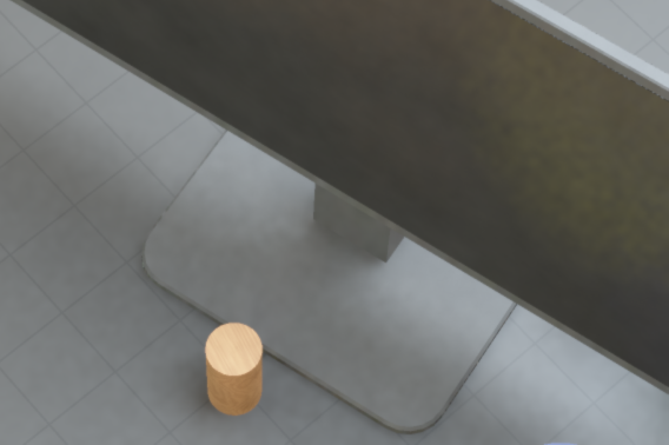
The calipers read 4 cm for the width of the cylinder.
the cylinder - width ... 4 cm
